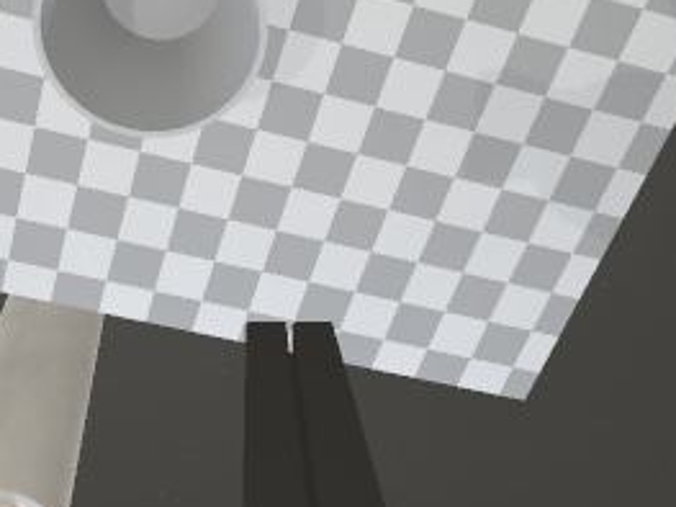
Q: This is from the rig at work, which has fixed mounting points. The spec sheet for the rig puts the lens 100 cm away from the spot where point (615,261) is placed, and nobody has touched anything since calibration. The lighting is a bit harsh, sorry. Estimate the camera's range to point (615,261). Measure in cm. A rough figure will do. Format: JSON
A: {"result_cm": 100}
